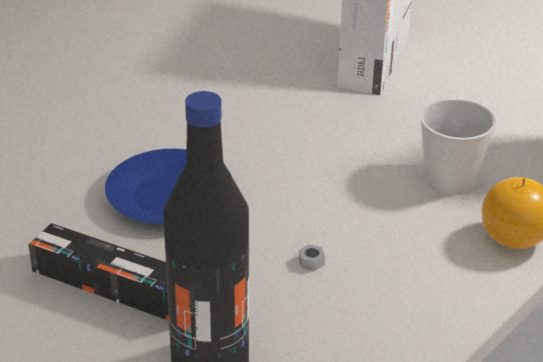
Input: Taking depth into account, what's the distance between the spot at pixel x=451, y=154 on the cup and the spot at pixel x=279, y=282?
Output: 25.6 cm
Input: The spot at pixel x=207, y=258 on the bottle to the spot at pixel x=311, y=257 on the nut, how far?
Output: 27.6 cm
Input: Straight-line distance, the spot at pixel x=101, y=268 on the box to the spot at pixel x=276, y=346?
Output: 19.6 cm
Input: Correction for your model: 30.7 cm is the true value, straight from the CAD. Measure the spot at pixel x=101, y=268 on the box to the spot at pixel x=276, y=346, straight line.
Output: 30.7 cm
